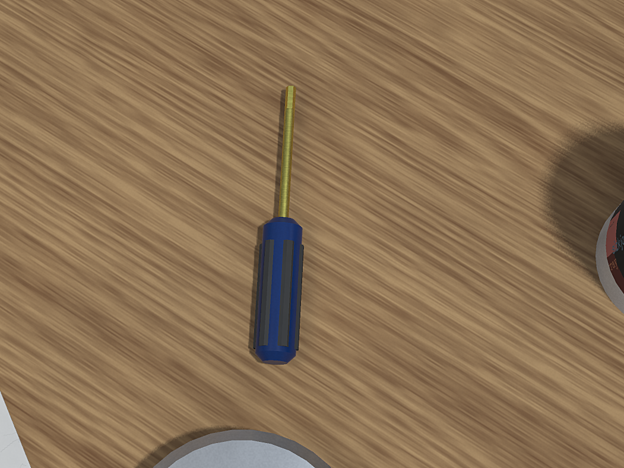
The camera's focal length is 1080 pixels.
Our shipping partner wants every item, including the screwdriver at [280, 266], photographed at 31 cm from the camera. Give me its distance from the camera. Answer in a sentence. Seen from the camera, the screwdriver at [280, 266] lies at a depth of 40.4 cm.
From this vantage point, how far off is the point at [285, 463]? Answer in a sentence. The depth of the point at [285, 463] is 36.5 cm.
